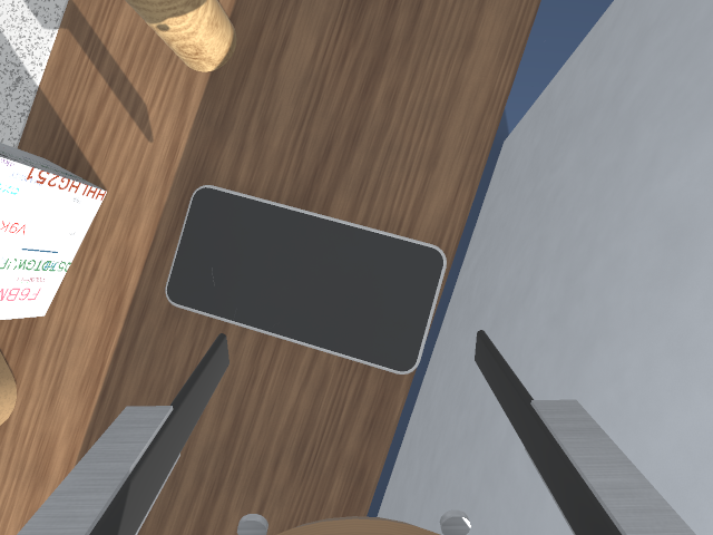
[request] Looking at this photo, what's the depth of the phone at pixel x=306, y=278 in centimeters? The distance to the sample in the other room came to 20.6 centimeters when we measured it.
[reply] 23.5 cm
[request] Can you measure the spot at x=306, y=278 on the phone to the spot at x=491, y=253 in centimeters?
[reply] 66.6 cm
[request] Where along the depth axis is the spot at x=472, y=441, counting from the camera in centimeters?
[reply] 54.6 cm
